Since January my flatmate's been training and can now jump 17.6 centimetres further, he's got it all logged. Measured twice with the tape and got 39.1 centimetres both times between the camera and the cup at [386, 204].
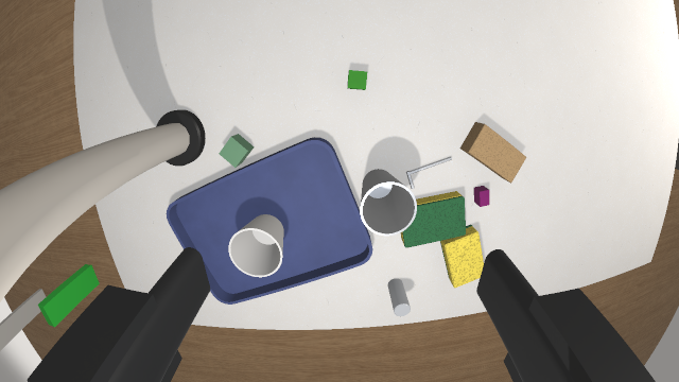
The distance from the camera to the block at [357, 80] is 34.7 centimetres.
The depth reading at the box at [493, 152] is 36.3 centimetres.
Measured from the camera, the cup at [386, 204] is 39.1 centimetres away.
